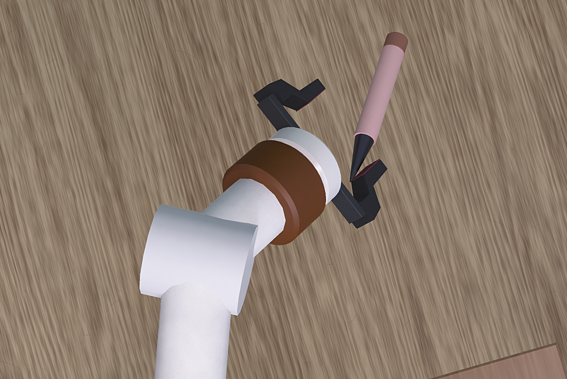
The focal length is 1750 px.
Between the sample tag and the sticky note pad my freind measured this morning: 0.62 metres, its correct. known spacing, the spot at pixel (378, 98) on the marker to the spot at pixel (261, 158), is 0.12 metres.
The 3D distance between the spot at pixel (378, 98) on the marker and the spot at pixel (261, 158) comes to 0.12 metres.
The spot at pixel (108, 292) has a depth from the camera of 1.85 metres.
